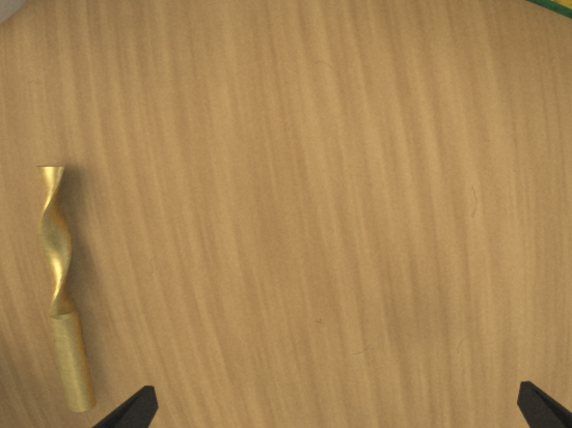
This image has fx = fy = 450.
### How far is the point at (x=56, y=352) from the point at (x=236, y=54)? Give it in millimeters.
106 mm

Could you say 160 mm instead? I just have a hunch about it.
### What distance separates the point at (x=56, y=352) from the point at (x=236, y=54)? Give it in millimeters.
106 mm

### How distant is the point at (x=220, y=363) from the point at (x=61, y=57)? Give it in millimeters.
105 mm

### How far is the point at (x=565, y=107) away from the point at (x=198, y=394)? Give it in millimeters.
145 mm

